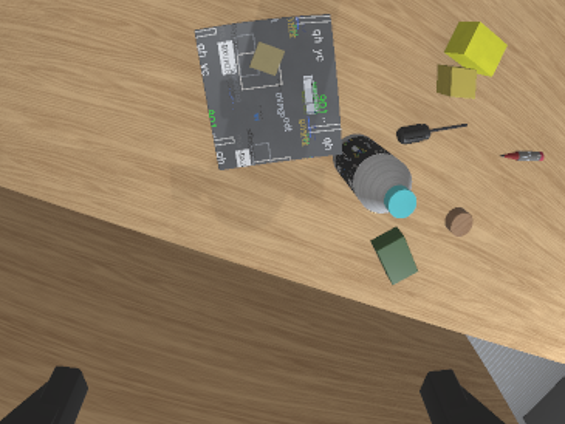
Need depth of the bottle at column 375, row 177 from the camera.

373 millimeters

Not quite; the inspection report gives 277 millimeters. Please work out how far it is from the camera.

277 millimeters

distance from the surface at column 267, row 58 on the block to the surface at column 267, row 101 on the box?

38 millimeters

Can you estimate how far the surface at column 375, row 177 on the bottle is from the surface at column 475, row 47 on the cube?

168 millimeters

